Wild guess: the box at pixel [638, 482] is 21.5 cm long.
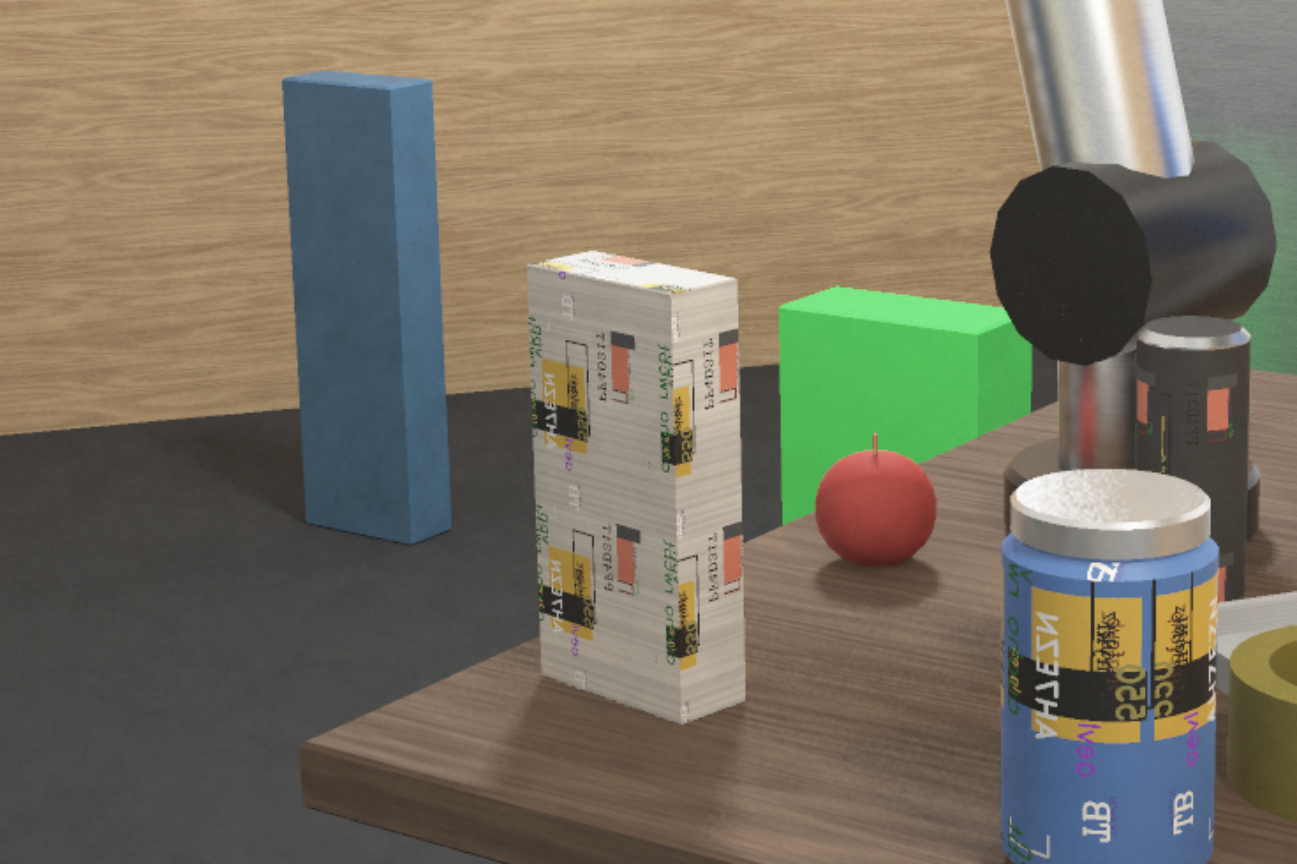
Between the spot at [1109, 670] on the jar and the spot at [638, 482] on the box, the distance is 26.5 cm.
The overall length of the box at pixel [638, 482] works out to 19.4 cm.
